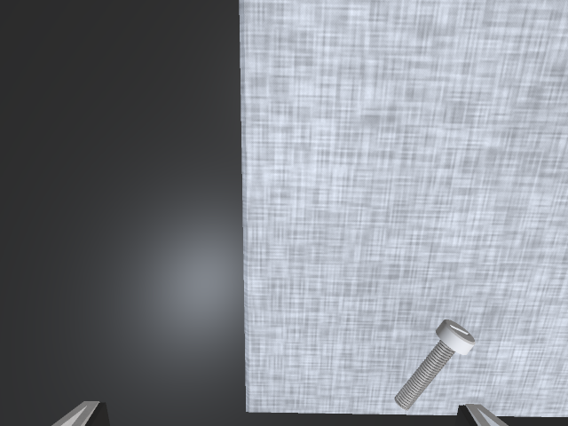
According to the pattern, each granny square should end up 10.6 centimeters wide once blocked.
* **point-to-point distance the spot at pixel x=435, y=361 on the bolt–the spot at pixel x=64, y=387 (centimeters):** 139.6
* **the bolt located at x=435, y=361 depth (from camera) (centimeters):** 15.7
